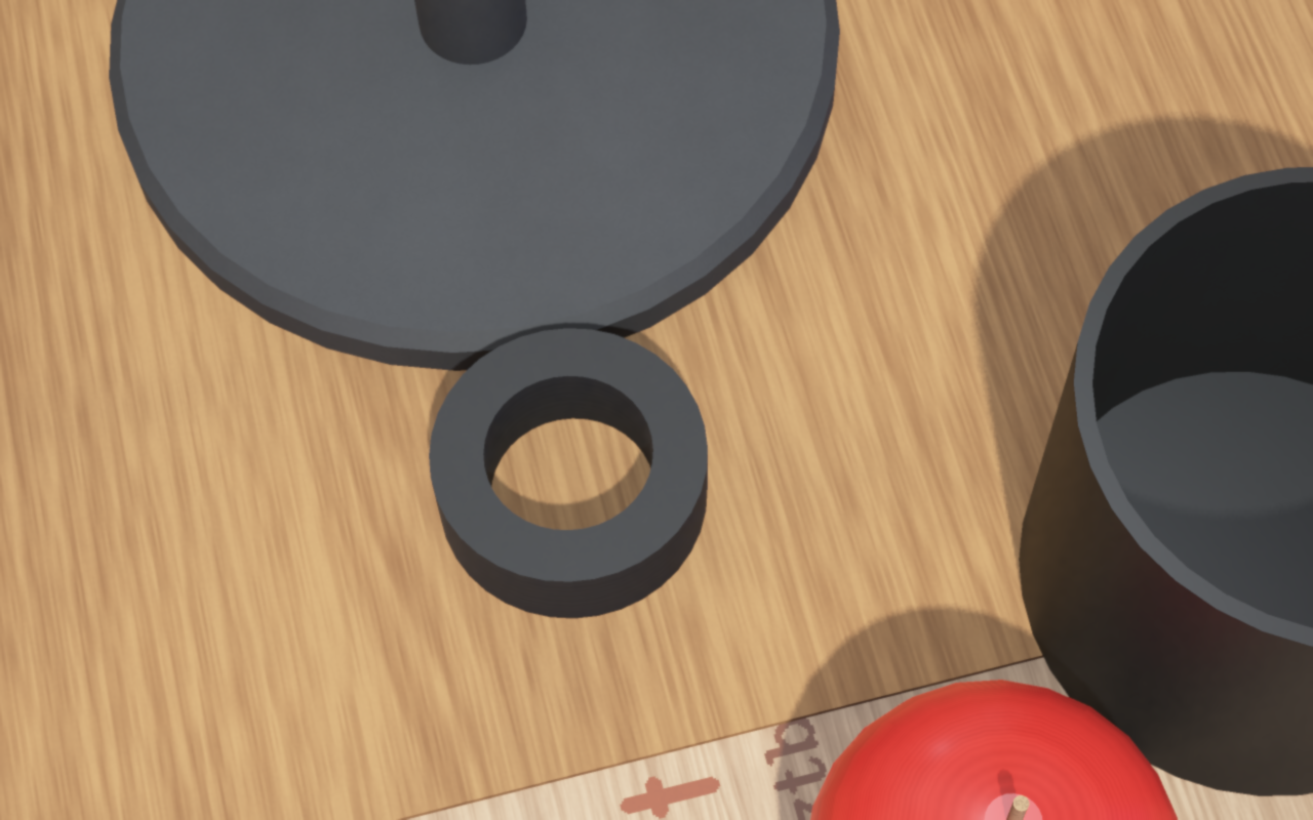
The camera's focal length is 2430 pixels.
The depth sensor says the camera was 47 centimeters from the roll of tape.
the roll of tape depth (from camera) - 47 centimeters
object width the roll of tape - 5 centimeters
